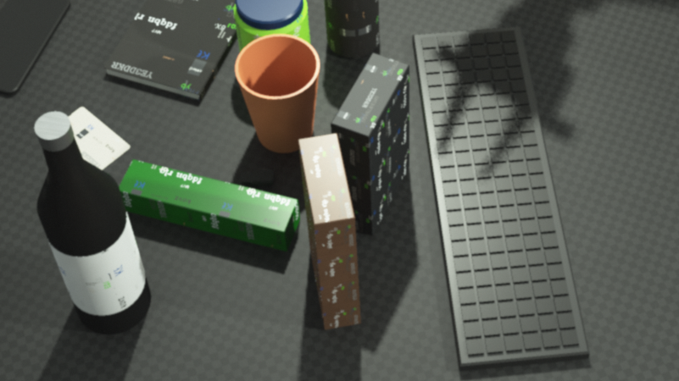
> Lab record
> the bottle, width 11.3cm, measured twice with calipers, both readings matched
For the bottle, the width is 11.3cm.
